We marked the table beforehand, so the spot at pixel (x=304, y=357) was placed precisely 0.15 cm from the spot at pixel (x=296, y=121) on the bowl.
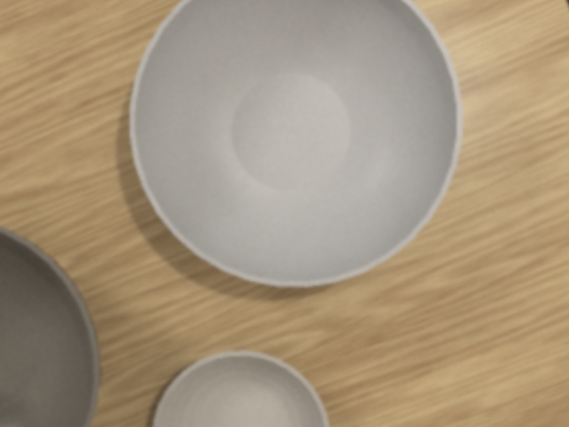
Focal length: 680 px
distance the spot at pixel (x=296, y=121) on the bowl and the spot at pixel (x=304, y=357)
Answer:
It looks closer to 0.149m, so I'd double-check that 0.15 cm.
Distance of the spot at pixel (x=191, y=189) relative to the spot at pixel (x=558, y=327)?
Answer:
About 0.244m
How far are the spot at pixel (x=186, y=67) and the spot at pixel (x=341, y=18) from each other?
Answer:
About 0.098m
